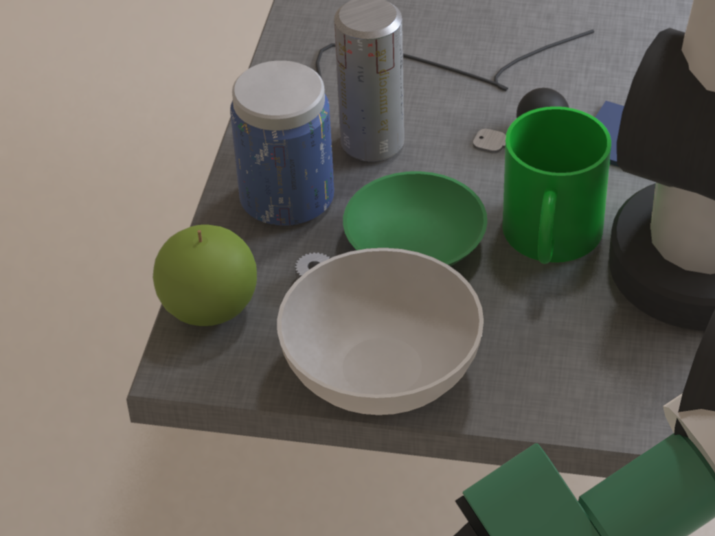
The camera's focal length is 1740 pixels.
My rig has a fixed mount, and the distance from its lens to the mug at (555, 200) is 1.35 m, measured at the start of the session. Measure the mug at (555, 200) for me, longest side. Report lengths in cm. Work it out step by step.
Depth = 135.0 cm, as given
Edge pixels: (552, 261), (560, 107)
Size in the image = √((560 − 552)² + (261 − 107)²) = 154 px
Physical size = depth × size in the image / focal length = 135.0 × 154 / 1740 = 11.9 cm
